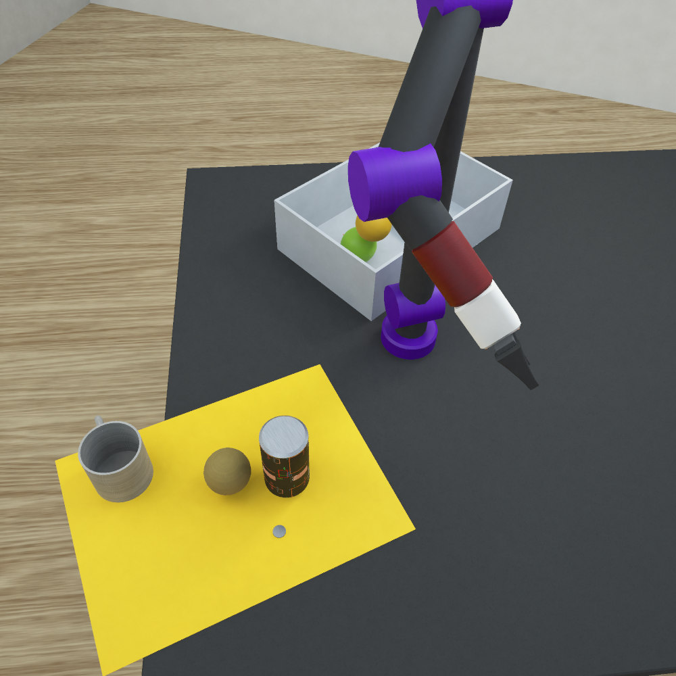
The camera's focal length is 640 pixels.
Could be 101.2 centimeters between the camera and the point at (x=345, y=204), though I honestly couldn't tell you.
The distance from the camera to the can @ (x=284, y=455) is 82.5 centimeters.
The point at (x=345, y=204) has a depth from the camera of 132.5 centimeters.
